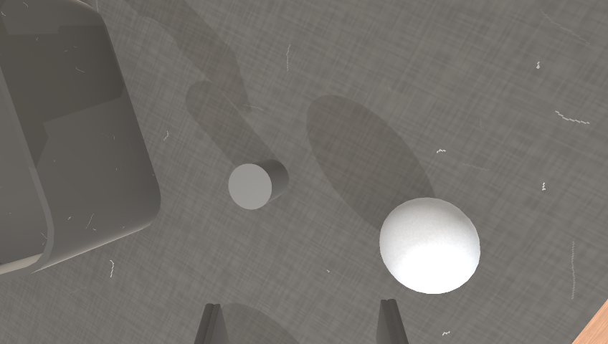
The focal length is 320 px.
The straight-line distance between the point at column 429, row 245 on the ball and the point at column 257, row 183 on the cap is 7.8 cm.
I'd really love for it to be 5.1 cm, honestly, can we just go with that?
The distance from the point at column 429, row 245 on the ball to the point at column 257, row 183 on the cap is 7.8 cm.
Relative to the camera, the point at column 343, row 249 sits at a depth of 17.4 cm.
